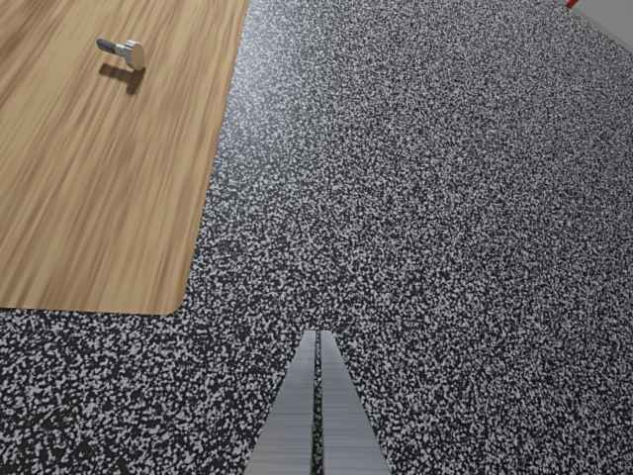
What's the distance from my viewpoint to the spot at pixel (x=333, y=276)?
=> around 18.5 cm
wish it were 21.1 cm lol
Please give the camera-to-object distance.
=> around 18.5 cm
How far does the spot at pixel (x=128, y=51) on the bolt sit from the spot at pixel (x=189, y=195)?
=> around 12.1 cm
